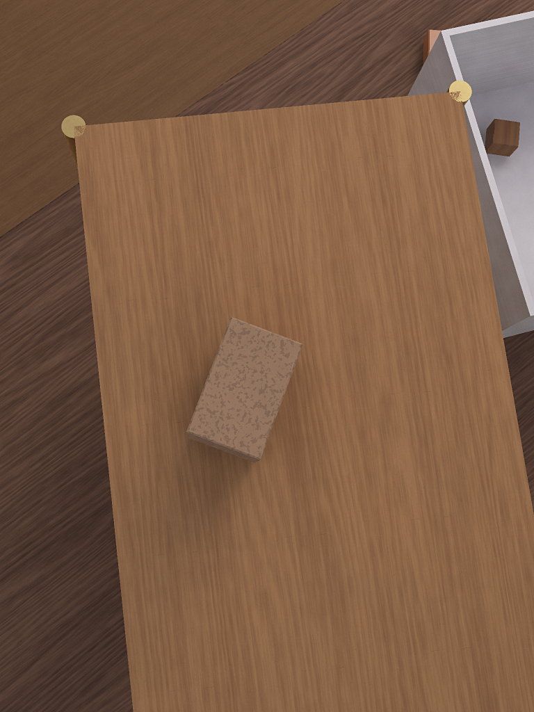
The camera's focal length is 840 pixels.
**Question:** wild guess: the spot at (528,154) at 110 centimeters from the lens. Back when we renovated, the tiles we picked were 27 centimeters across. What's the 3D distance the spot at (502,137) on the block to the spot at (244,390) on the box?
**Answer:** 68.5 centimeters

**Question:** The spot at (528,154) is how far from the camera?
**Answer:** 100.7 centimeters

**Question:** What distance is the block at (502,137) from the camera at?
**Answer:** 97.5 centimeters

